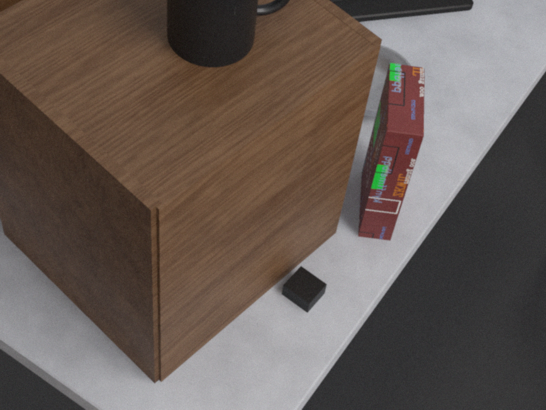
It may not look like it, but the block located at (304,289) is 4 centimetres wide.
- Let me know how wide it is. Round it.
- 4 centimetres
